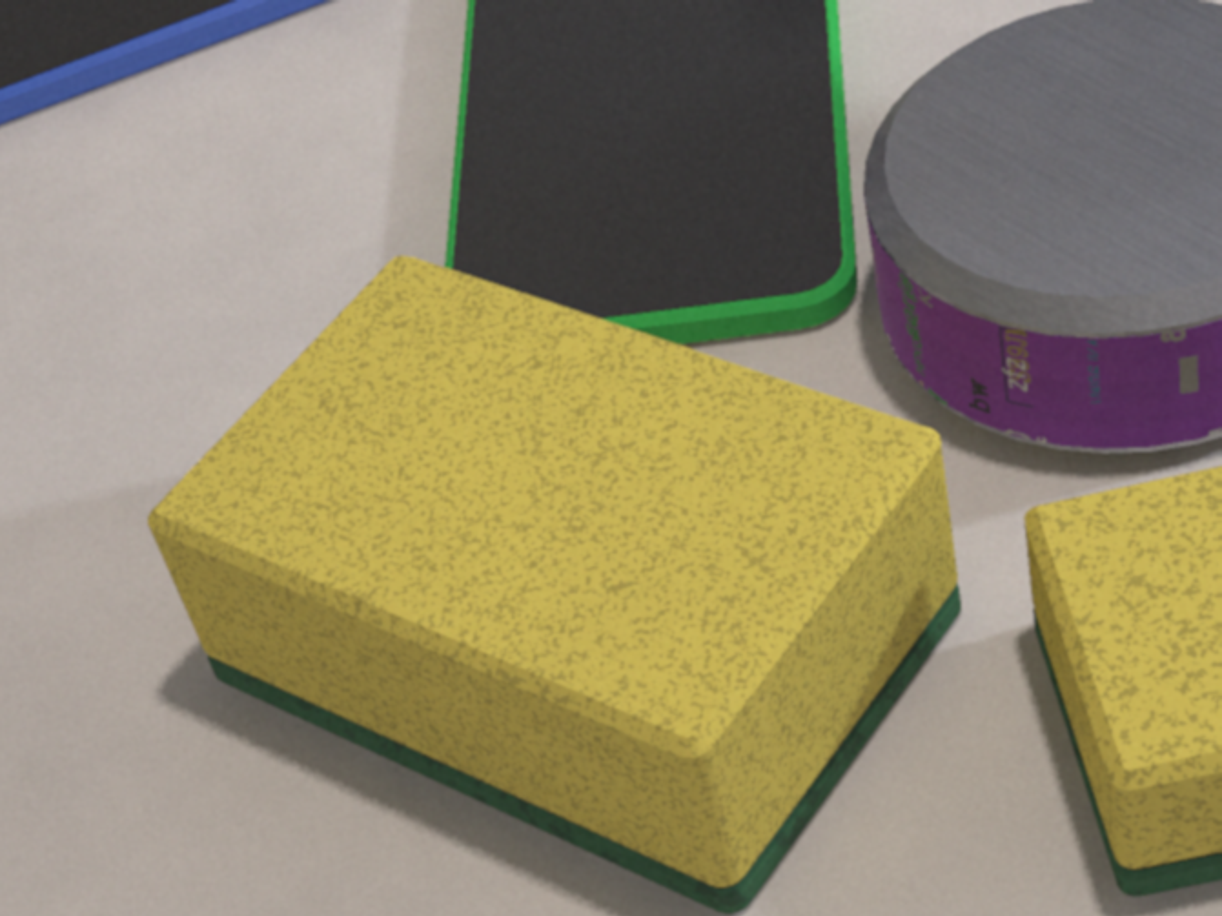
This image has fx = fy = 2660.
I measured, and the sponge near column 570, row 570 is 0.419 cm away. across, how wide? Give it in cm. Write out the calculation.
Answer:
0.419 cm can't be right, so I'll go by the picture.
Distance ~ 41.9 cm
Endpoints: (450, 788), (658, 338)
Apparent size = sqrt((658 - 450)**2 + (788 - 338)**2) = 496 px
Real size = distance * apparent size / focal length = 41.9 * 496 / 2660 = 7.8 cm
